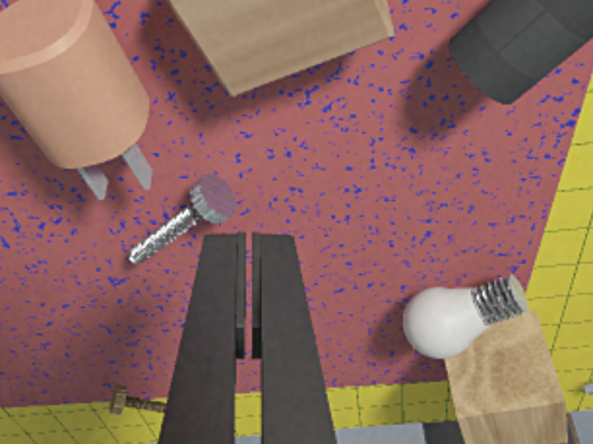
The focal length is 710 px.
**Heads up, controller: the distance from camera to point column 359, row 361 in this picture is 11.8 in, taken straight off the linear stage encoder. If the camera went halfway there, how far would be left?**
5.9 in.

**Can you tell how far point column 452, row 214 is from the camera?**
Approximately 9 in.

